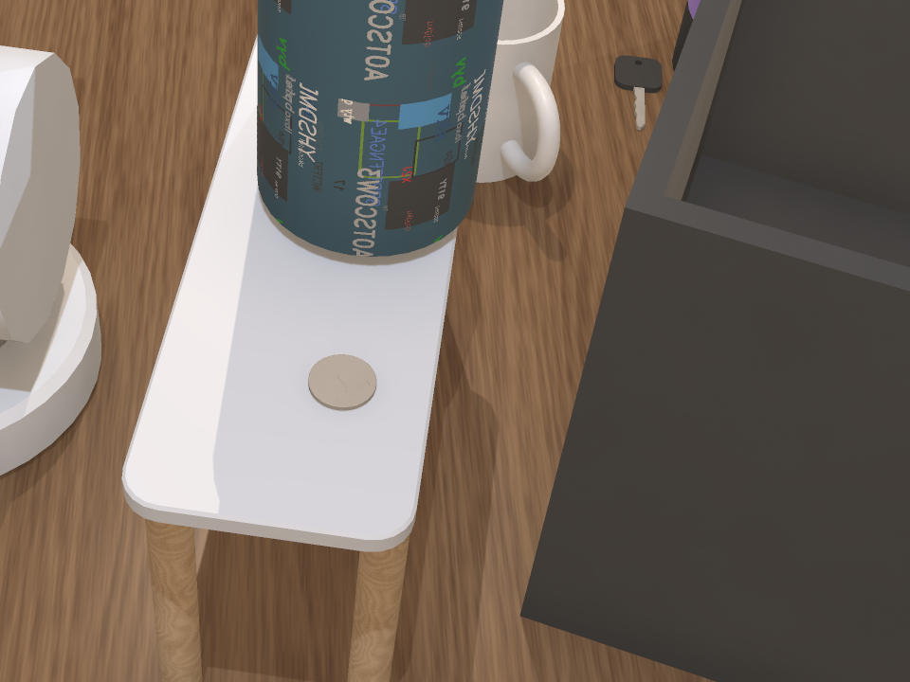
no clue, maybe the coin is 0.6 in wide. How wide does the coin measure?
0.8 in
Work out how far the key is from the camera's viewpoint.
31.5 in
